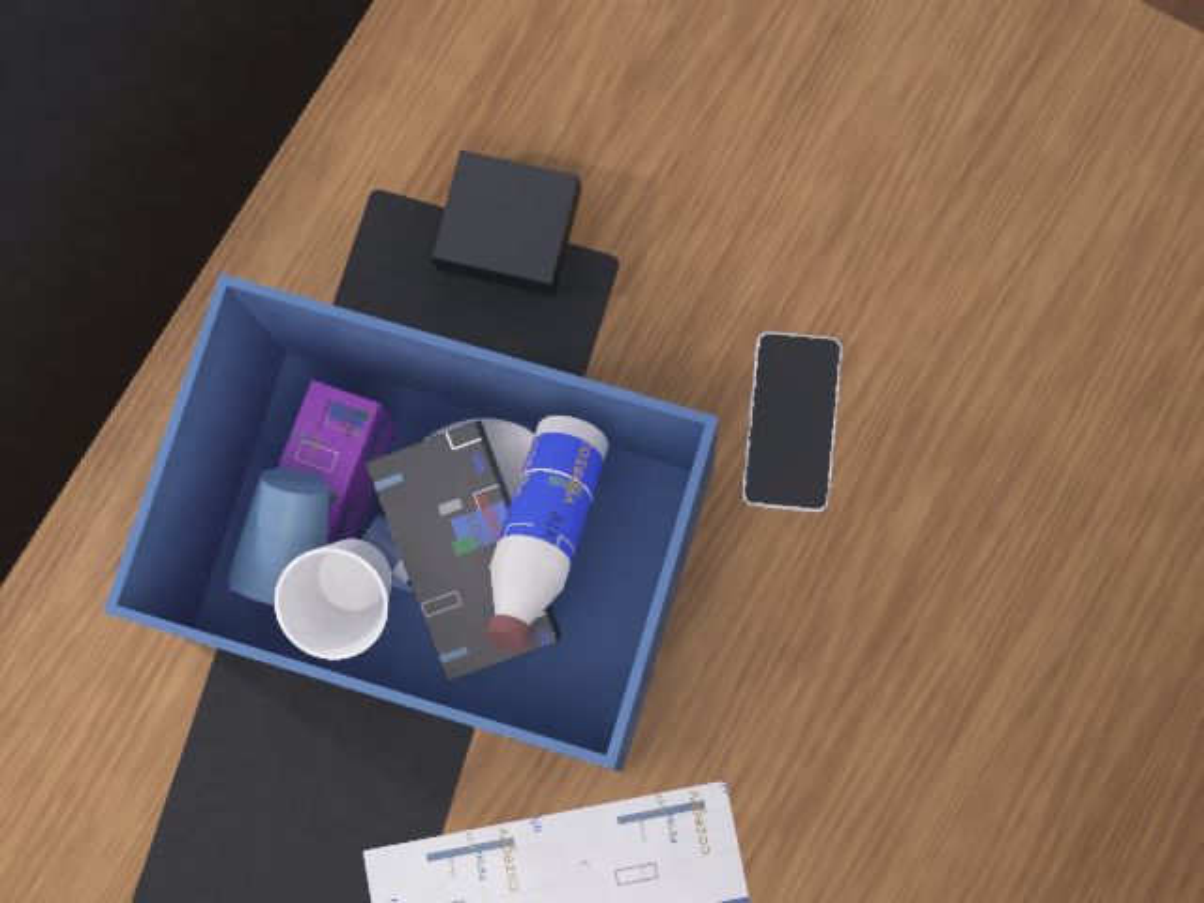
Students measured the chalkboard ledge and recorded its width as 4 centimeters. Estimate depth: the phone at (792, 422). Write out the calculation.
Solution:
True size ≈ 7.0 cm
Endpoints: (749, 418), (833, 425)
Apparent size = √((833 - 749)² + (425 - 418)²) = 84 px
Focal length ≈ 1910 px
Distance = focal length · true size / apparent size = 1910 · 7.0 / 84 = 159.2 cm
